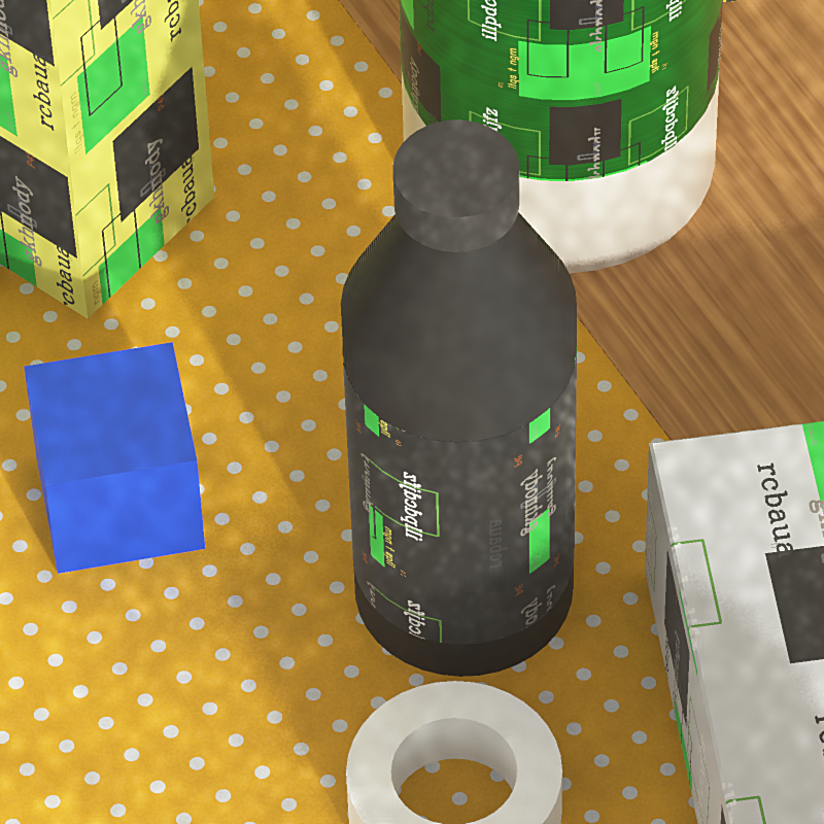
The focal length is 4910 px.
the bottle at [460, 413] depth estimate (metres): 1.191
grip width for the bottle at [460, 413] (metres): 0.057
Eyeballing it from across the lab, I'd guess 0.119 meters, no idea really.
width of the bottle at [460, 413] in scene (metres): 0.057
